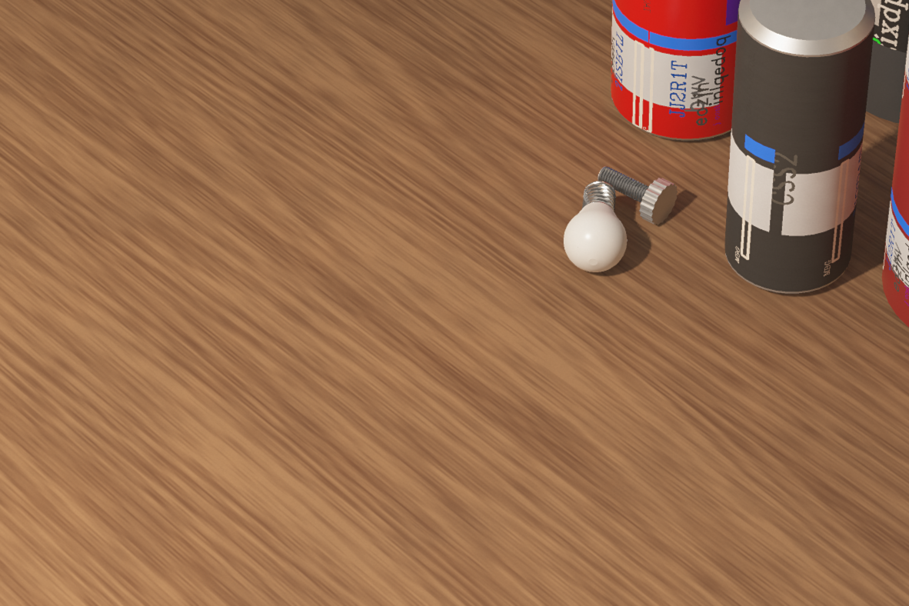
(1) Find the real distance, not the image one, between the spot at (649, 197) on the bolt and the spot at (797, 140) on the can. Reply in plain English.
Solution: Looks like 101 millimetres.
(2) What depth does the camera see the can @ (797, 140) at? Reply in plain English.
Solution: Maybe 1098 millimetres.
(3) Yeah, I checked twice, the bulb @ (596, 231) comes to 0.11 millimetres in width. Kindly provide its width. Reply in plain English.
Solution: That 0.11 millimetres doesn't fit this picture. I'd estimate 24 millimetres.
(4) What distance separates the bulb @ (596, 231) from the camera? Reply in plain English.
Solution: Approximately 1153 millimetres.
